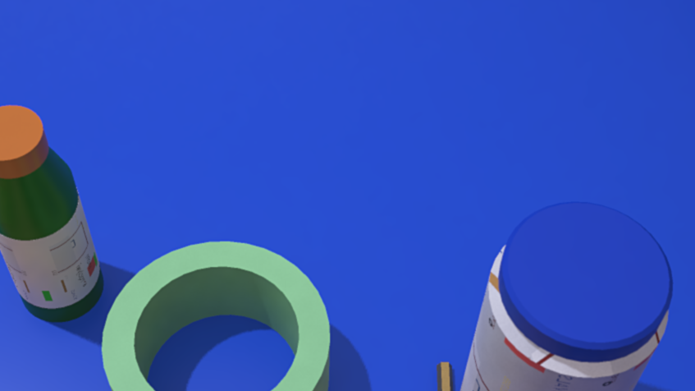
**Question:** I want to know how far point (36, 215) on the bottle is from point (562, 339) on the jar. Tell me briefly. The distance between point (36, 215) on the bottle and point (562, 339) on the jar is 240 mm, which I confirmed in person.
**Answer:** According to the information above, 240 mm.

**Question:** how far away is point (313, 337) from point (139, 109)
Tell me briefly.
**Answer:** It comes to 210 mm.

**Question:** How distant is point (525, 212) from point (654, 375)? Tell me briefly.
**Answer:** I get 117 mm.

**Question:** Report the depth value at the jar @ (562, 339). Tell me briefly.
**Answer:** 421 mm from the camera.

